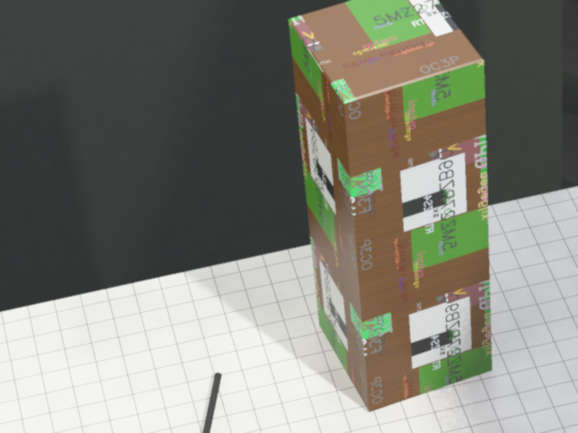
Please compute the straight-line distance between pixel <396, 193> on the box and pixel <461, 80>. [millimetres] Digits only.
65
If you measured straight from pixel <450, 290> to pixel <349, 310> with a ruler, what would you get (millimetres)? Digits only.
51
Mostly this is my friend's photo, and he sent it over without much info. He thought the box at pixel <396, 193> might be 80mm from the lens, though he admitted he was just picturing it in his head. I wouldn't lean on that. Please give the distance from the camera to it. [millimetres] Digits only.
1036
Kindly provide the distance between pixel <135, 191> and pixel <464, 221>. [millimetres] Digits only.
568
